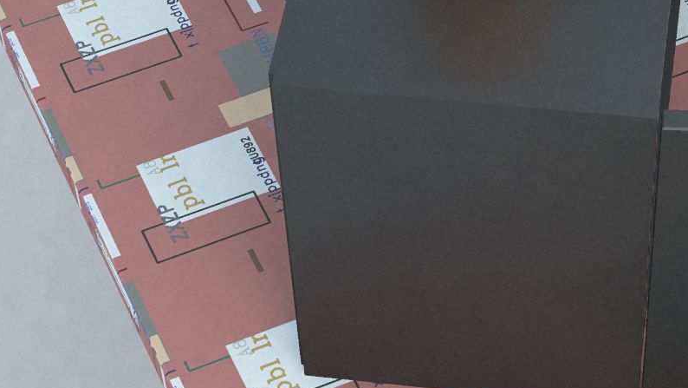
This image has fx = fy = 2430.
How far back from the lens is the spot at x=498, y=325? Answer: That's 1.4 m.
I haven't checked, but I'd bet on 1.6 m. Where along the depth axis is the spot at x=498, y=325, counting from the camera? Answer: Somewhere near 1.4 m.
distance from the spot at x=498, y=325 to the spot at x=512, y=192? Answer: Around 0.12 m.
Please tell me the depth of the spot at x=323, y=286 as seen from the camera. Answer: 1.4 m from the camera.
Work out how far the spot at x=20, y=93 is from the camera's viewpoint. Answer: 2.6 m.
